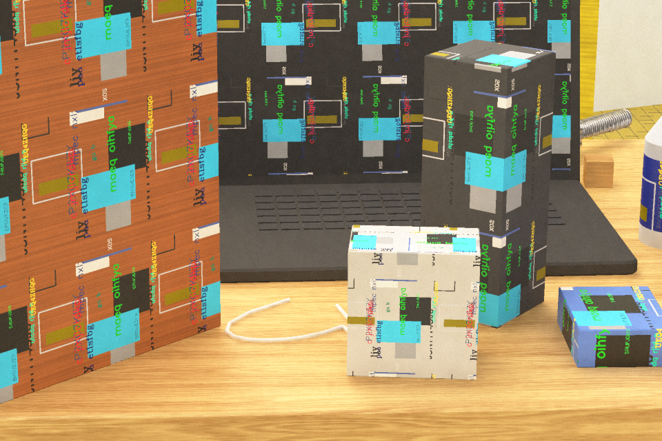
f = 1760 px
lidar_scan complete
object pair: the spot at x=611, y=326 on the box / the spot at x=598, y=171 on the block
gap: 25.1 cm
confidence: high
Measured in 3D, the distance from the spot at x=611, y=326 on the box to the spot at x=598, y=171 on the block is 25.1 cm.
